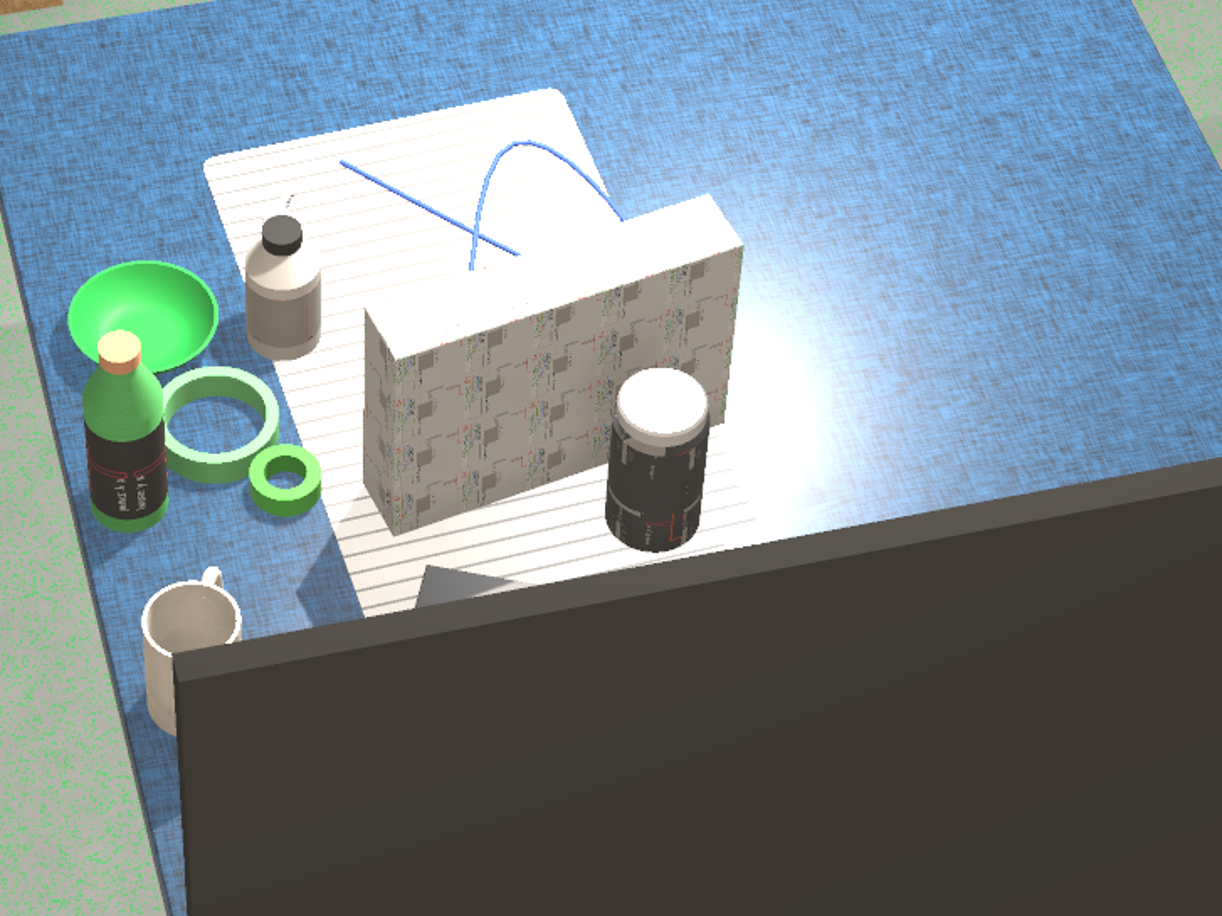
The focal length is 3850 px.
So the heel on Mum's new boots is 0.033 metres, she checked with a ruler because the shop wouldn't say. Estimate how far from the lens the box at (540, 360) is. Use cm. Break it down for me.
Actual size: about 28.3 cm
Opposite edges: (364, 426), (737, 302)
Apparent size = sqrt((737 - 364)^2 + (426 - 302)^2) = 393 px
Distance from the camera = focal length * actual size / apparent size = 3850 * 28.3 / 393 = 277.2 cm
